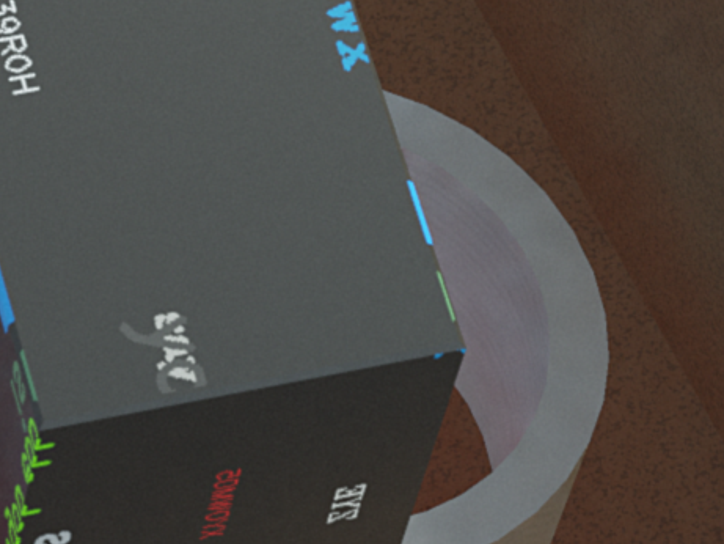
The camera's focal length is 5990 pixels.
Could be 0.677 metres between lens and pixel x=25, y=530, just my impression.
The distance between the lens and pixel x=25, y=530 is 0.788 metres.
